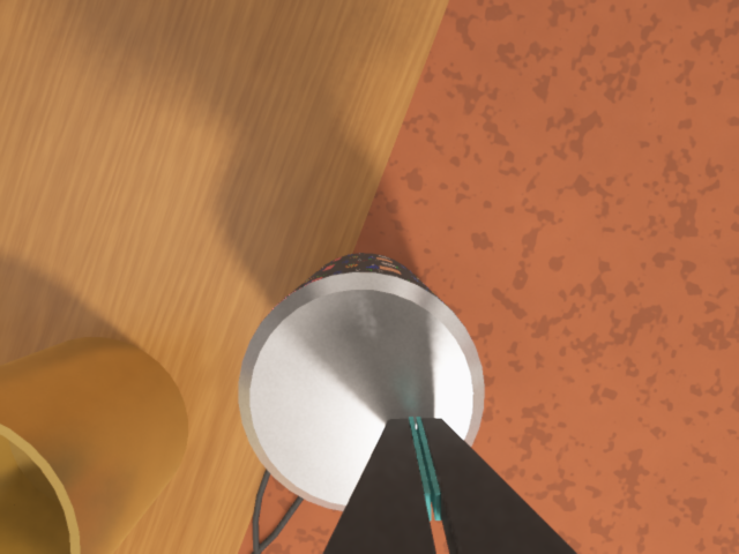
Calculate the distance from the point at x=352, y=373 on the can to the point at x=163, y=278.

Around 15.5 centimeters.

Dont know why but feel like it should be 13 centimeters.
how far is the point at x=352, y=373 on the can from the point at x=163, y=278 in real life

Around 15.5 centimeters.

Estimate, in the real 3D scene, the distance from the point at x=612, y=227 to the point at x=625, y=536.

Around 15.8 centimeters.

